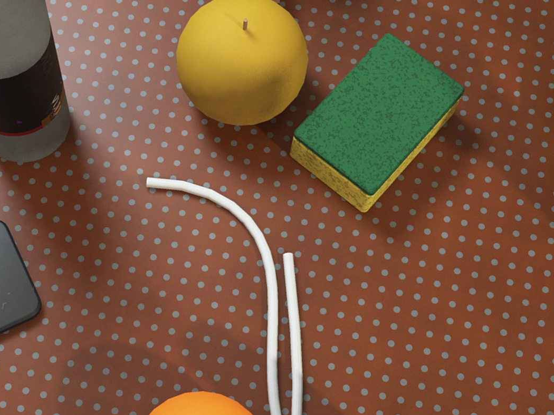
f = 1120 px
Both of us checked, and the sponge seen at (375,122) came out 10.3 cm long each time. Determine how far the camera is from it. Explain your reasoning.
Real size = 10.3 cm (from the question)
Opposite edges: (322, 180), (428, 61)
Size in the image = sqrt((428 - 322)**2 + (180 - 61)**2) = 159 px
Depth = focal length * real size / size in the image = 1120 * 10.3 / 159 = 72.6 cm
